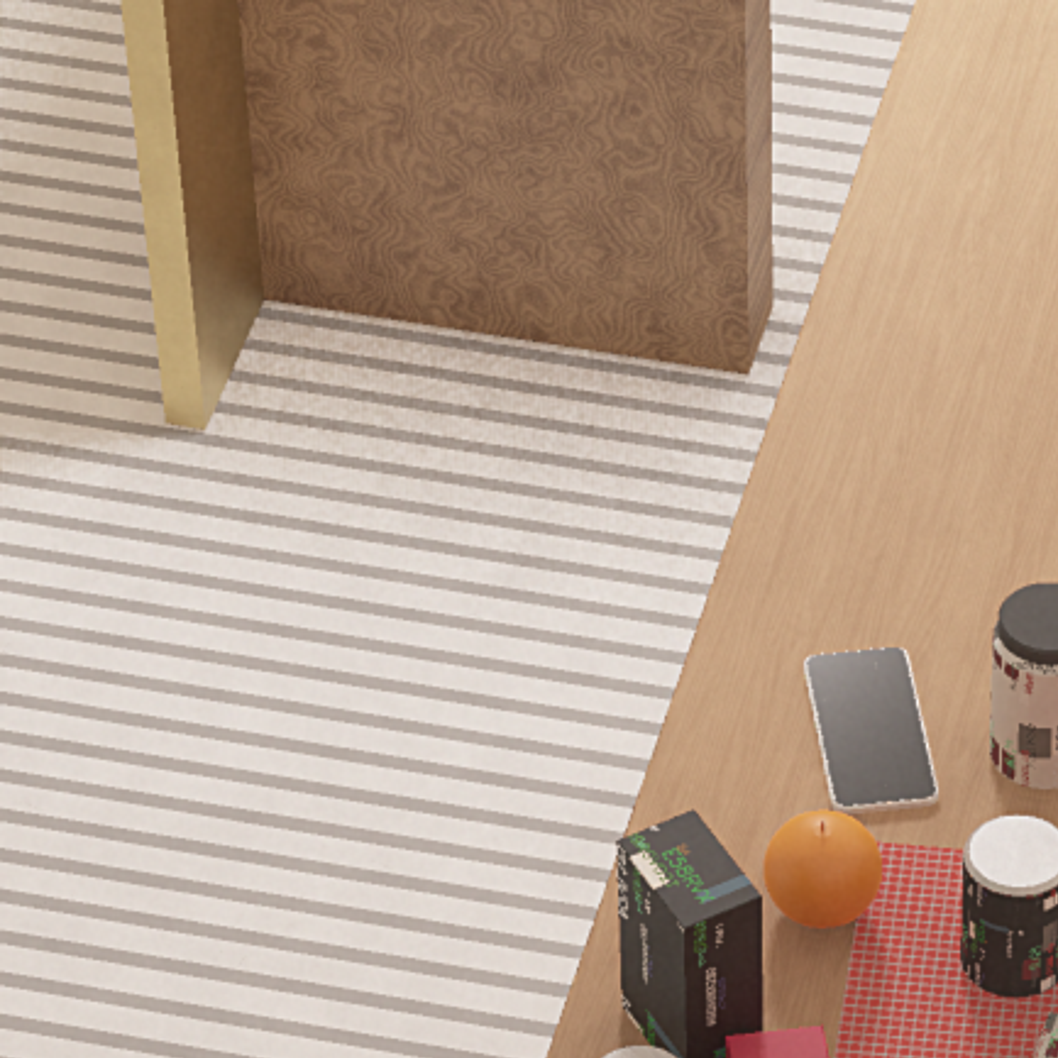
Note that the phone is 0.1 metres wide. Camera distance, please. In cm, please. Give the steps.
True size ≈ 10.0 cm (given)
Edge pixels: (818, 741), (921, 720)
Size in pixels = √((921 − 818)² + (741 − 720)²) = 105 px
Focal length ≈ 5770 px
Depth = focal length × true size ÷ size in pixels = 5770 × 10.0 ÷ 105 = 549.5 cm
